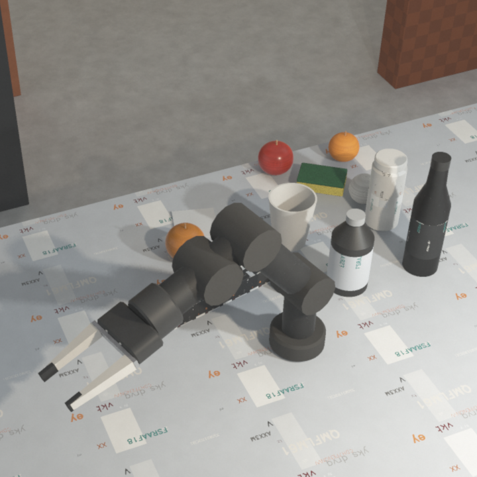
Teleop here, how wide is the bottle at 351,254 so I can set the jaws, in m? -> 0.07m
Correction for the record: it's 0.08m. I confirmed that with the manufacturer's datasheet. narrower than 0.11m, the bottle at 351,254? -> Yes
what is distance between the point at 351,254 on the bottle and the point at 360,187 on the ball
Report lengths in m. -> 0.3m
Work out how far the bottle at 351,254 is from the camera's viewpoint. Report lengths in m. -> 1.89m
